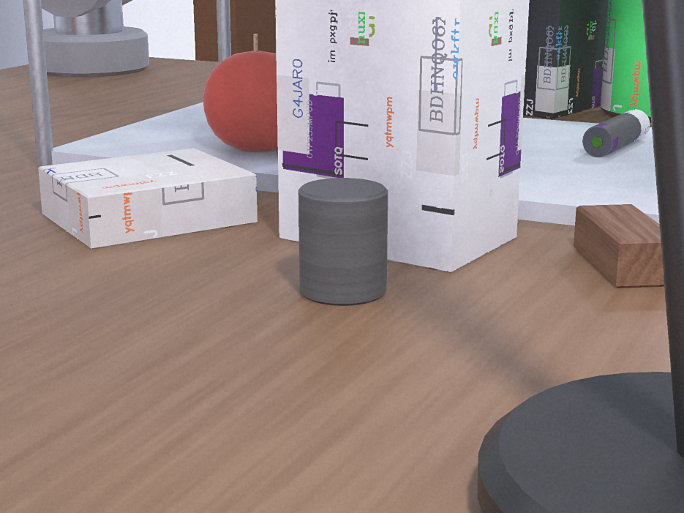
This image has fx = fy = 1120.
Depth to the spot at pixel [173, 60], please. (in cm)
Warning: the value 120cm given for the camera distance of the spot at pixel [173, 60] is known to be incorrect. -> Approximately 111.3cm.
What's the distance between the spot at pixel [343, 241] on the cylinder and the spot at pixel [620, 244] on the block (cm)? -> Approximately 11.3cm.
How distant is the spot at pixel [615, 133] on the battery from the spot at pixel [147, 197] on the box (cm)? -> Approximately 28.1cm.
